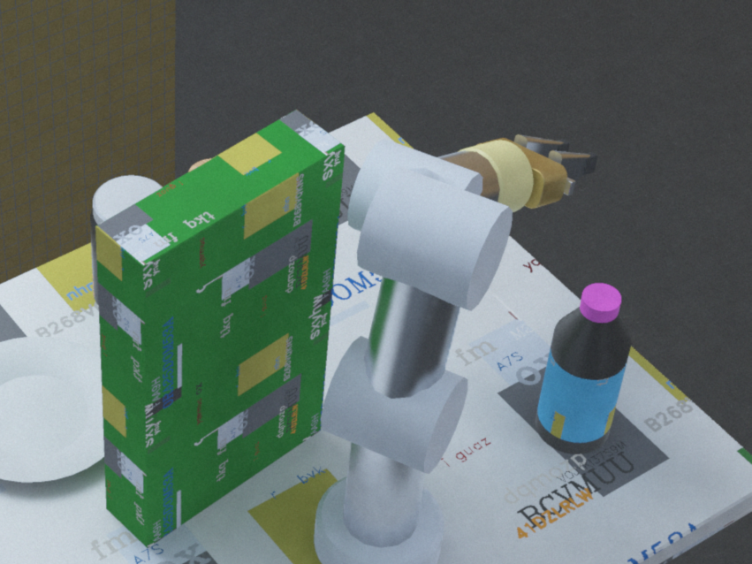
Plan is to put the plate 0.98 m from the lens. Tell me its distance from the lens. 1.67 m.
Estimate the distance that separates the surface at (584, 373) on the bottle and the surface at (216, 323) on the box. 0.32 m.
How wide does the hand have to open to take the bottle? 0.06 m.
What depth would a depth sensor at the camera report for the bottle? 1.58 m.
